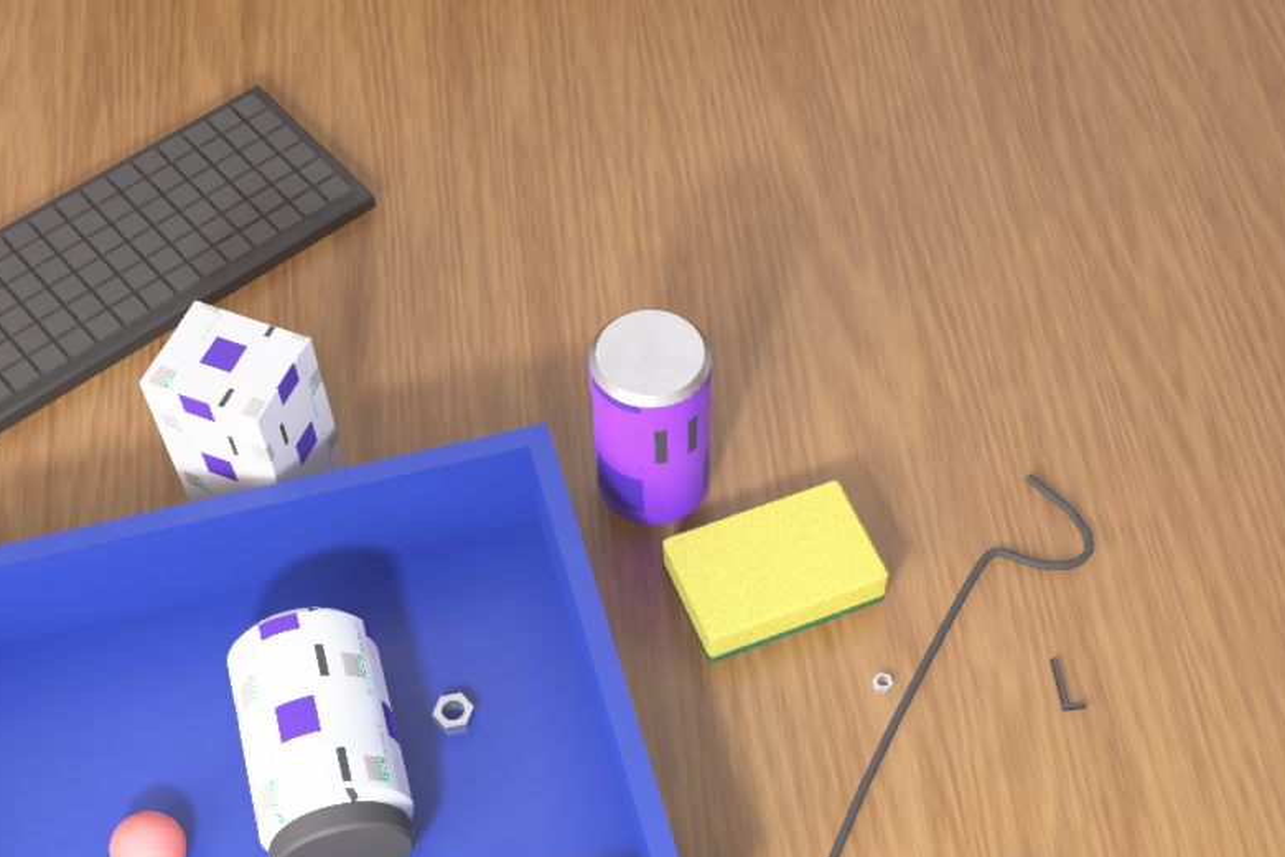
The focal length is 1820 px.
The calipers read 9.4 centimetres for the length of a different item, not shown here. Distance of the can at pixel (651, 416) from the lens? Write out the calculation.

Physical size ≈ 6.3 cm
Endpoints: (593, 416), (710, 416)
Apparent size = 710 - 593 = 117 px
Distance from the camera = focal length · physical size / apparent size = 1820 · 6.3 / 117 = 98.0 cm
